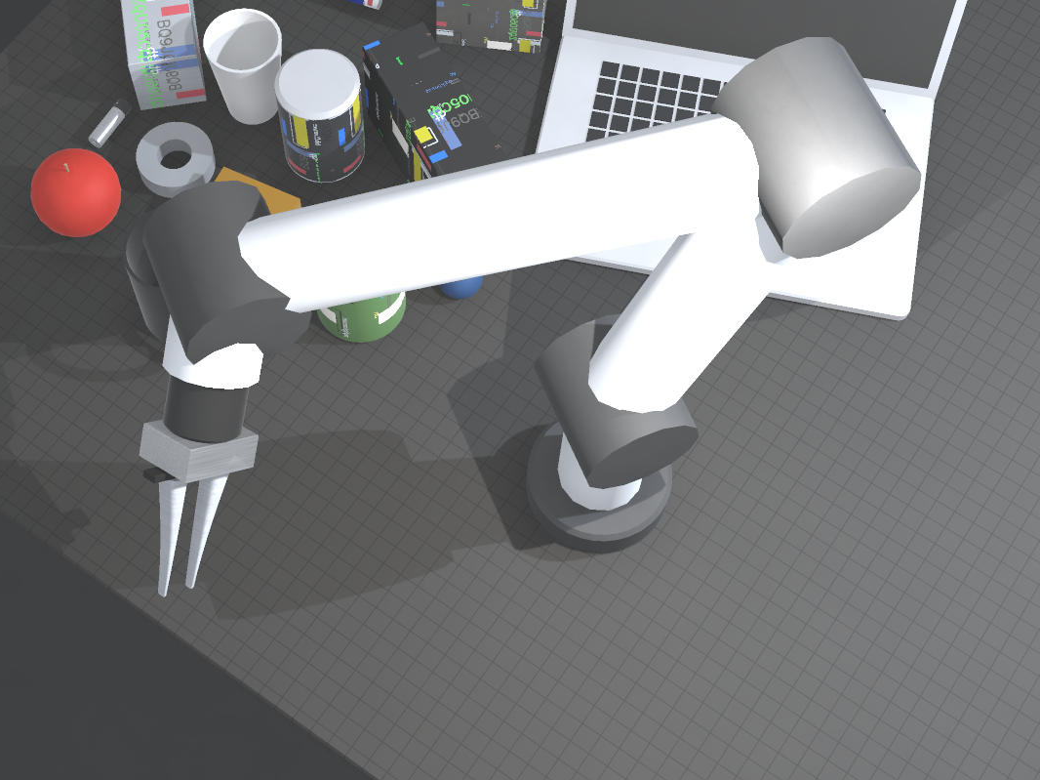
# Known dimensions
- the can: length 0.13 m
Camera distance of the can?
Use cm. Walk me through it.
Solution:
Actual size ≈ 13.0 cm (given)
Edges: (314, 48), (325, 182)
Size in pixels = √((325 − 314)² + (182 − 48)²) = 134 px
Focal length ≈ 1700 px
Depth = focal length × actual size ÷ size in pixels = 1700 × 13.0 ÷ 134 = 164.9 cm
